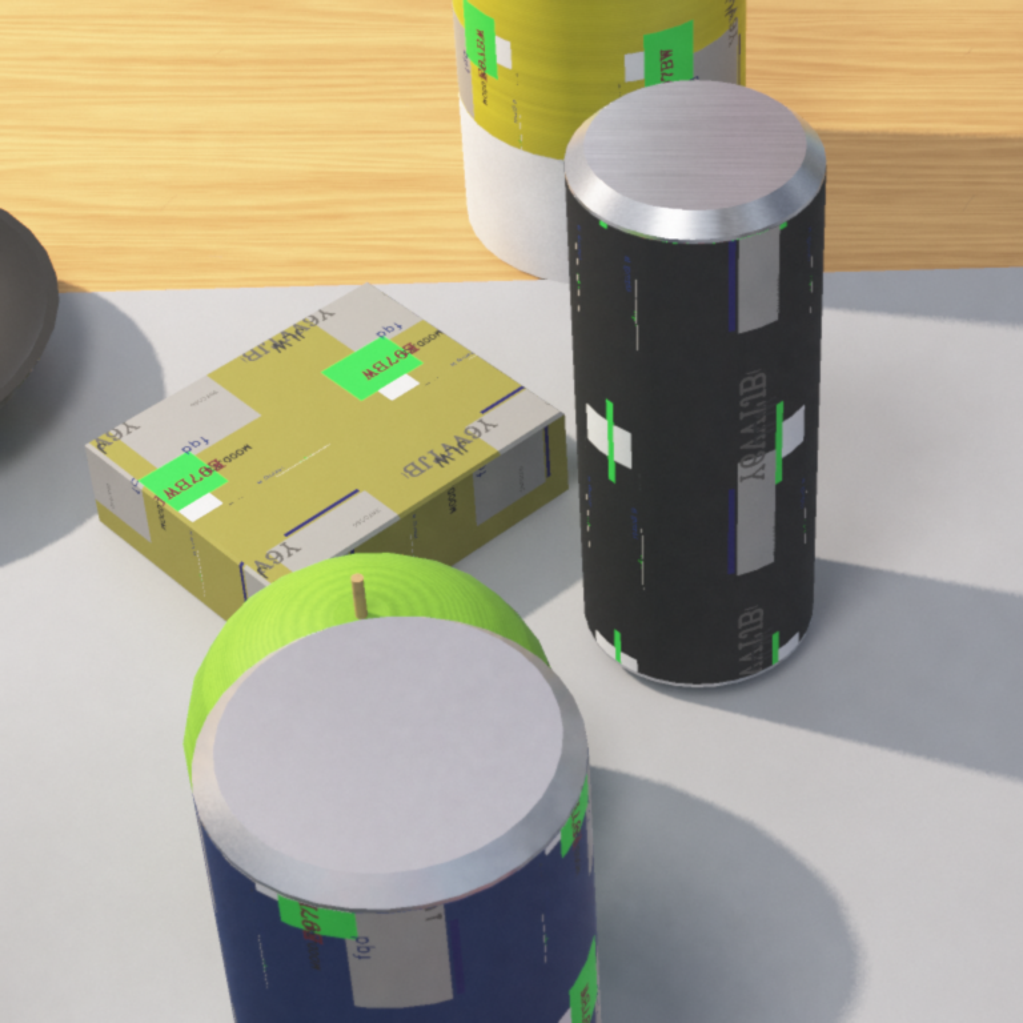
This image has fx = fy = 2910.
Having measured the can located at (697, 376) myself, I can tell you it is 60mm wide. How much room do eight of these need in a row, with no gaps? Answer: 480mm
